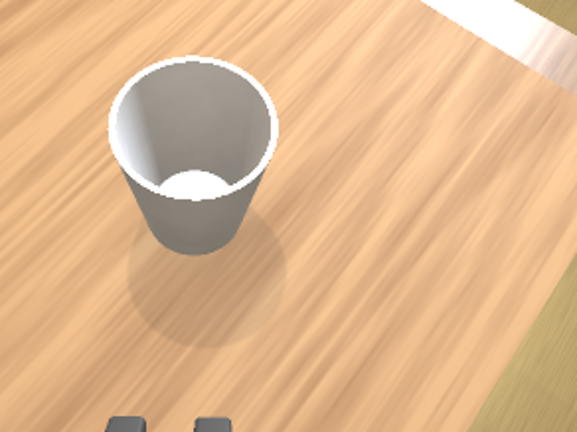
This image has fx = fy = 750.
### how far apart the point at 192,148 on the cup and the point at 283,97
About 8.2 cm.

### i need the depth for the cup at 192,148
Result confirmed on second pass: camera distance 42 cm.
42 cm.

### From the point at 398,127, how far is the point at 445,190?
About 5 cm.

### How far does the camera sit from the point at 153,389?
About 38.6 cm.

